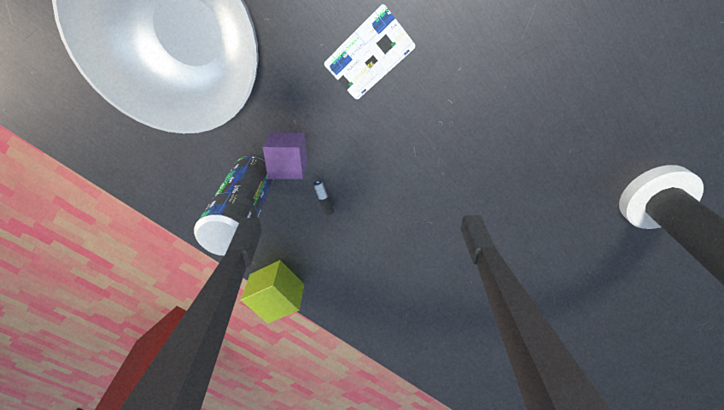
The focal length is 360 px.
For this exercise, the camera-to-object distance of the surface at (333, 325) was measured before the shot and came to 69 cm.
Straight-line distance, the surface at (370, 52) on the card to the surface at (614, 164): 36.5 cm.
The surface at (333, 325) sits 69 cm from the camera.
